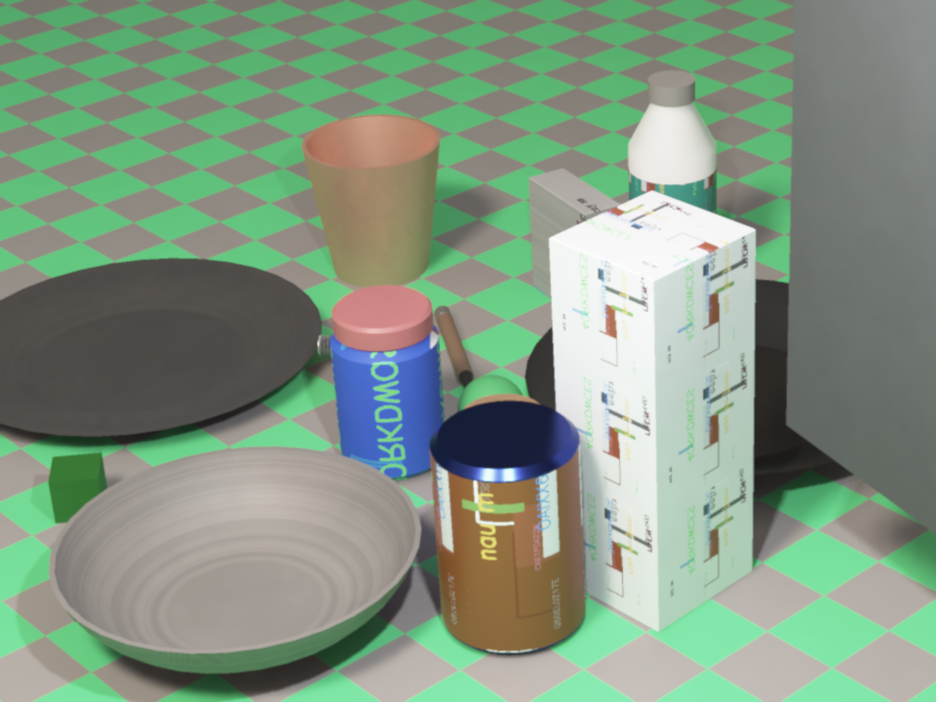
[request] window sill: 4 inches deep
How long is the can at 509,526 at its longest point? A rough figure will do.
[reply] 5 inches
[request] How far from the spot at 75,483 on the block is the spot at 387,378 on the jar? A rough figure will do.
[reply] 7 inches
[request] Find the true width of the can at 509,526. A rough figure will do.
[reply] 3 inches
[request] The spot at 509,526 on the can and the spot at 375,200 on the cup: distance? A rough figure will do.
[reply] 16 inches
